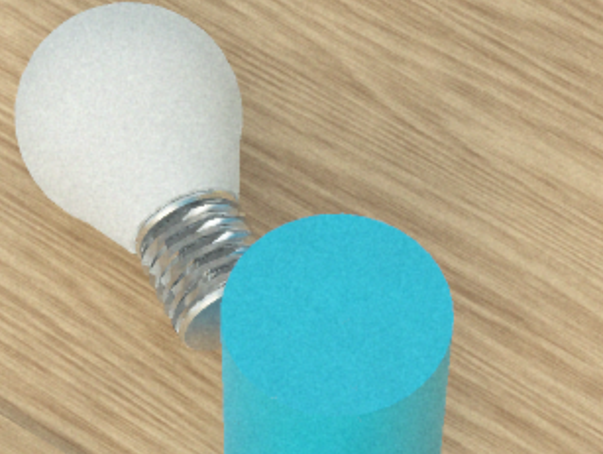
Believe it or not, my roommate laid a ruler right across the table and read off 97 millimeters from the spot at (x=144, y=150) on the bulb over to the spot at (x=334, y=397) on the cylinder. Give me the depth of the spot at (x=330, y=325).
664 millimeters from the camera.
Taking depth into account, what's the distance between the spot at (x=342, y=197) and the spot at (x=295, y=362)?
It comes to 119 millimeters.
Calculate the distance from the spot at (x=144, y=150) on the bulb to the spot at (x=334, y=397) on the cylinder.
It comes to 97 millimeters.
